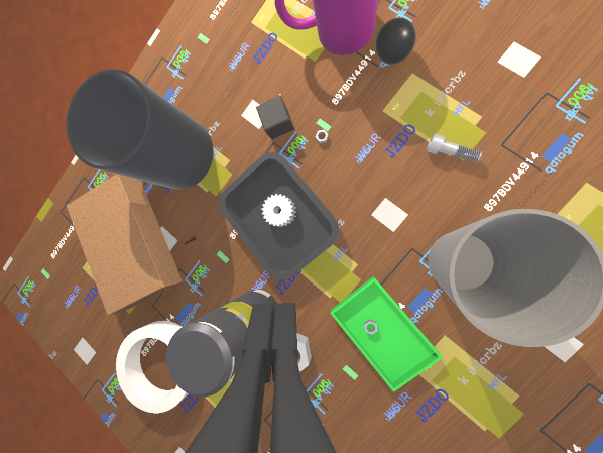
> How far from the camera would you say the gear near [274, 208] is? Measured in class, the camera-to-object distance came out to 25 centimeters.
25 centimeters
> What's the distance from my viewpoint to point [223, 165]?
27.8 centimeters
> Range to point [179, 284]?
28.4 centimeters
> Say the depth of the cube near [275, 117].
24.3 centimeters
